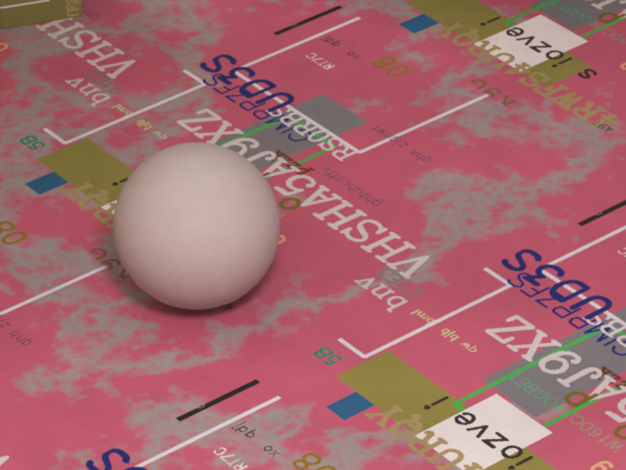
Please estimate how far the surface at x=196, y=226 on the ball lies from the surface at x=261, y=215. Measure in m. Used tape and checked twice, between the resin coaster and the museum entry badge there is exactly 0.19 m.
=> 0.03
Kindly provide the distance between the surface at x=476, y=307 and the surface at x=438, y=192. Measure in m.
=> 0.09
